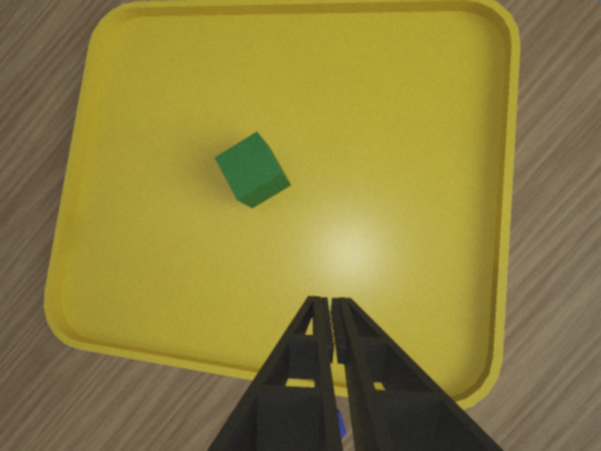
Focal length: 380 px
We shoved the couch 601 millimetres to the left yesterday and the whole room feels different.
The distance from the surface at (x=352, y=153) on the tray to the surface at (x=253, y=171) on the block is 59 millimetres.
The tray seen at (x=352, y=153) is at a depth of 215 millimetres.
